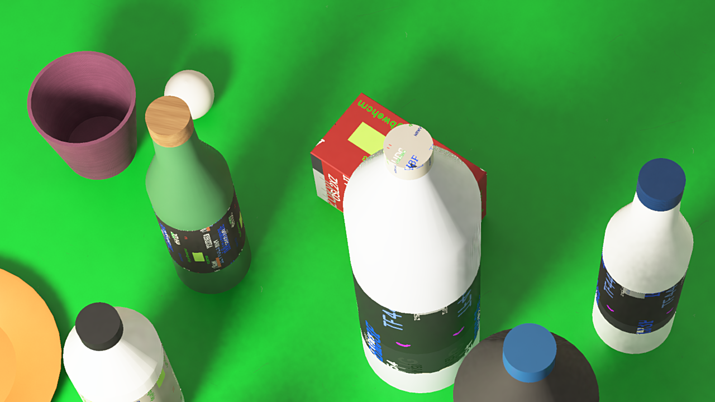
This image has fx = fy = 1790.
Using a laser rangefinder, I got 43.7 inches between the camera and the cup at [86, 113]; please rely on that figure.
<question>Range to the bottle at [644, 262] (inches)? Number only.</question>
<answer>36.5</answer>
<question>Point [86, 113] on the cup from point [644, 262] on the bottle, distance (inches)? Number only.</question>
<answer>14.8</answer>
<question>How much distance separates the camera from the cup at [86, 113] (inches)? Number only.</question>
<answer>43.7</answer>
